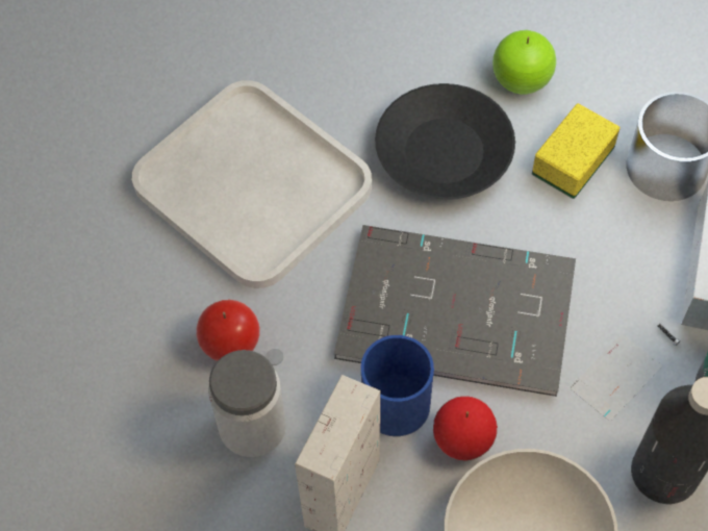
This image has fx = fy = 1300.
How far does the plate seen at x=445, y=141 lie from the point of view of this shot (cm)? 148 cm.
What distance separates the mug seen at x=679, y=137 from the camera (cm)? 147 cm.
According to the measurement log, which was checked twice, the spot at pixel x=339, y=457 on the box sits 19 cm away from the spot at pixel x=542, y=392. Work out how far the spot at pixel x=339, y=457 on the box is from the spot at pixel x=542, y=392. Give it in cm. 19 cm.
